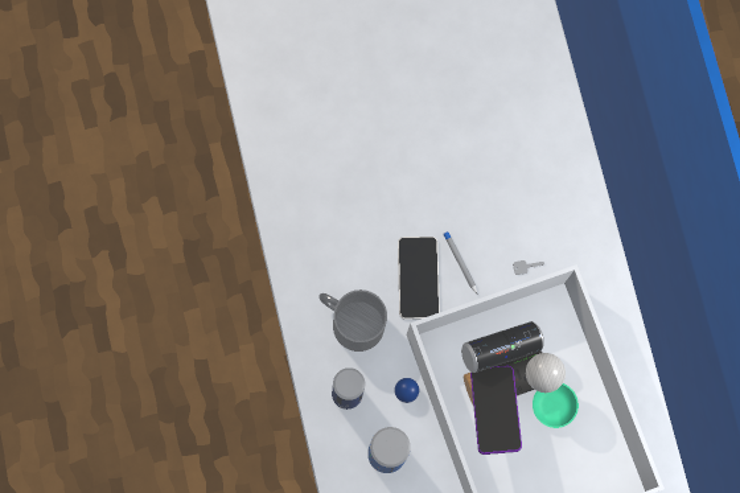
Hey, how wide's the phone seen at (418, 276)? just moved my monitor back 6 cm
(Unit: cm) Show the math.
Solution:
Depth ≈ 300.9 cm
Opposite edges: (399, 278), (438, 277)
Span in the image = sqrt((438 - 399)^2 + (278 - 277)^2) = 39 px
Focal length ≈ 1730 px
Physical span = depth * span in the image / focal length = 300.9 * 39 / 1730 = 6.8 cm
